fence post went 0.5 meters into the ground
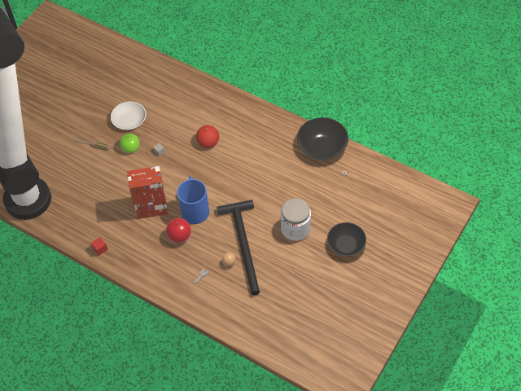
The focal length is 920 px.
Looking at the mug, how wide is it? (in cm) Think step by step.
Distance from the camera ≈ 269.0 cm
Opposite edges: (179, 202), (206, 197)
Span in pixels = √((206 − 179)² + (202 − 197)²) = 27 px
Real span = distance from the camera × span in pixels / focal length = 269.0 × 27 / 920 = 7.9 cm
